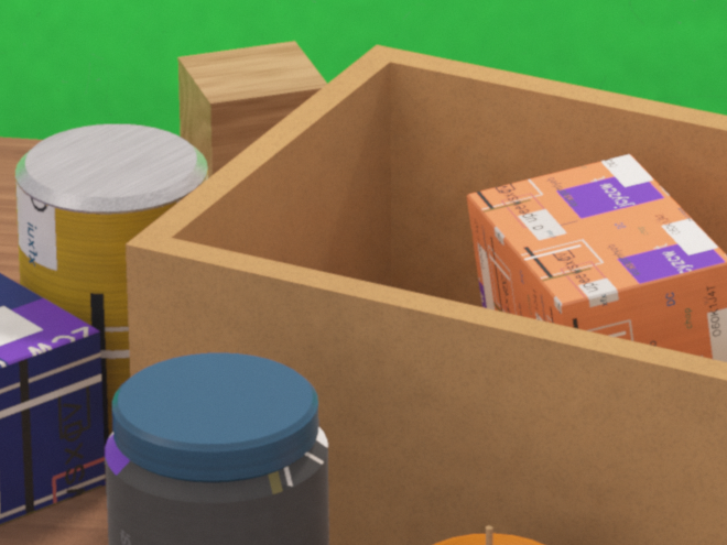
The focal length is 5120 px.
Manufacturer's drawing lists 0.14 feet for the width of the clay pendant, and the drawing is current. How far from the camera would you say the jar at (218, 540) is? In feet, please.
5.7 feet

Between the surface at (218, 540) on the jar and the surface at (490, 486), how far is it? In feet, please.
0.5 feet

